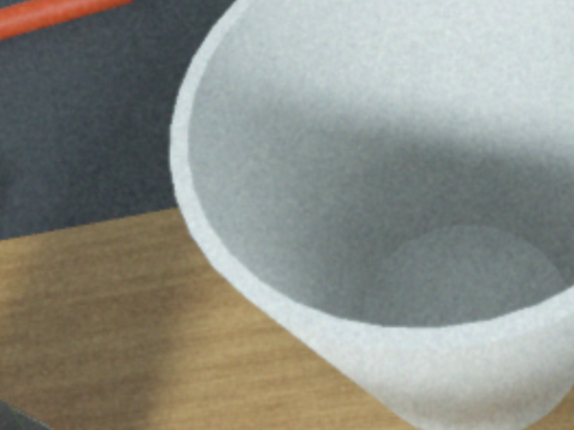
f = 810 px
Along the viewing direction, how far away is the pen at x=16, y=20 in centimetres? Roughly 30.1 centimetres.
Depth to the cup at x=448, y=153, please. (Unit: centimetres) Roughly 19.4 centimetres.
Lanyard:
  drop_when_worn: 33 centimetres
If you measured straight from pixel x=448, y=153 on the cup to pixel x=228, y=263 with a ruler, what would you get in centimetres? Roughly 9.1 centimetres.
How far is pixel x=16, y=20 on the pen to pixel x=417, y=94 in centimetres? Roughly 18.5 centimetres.
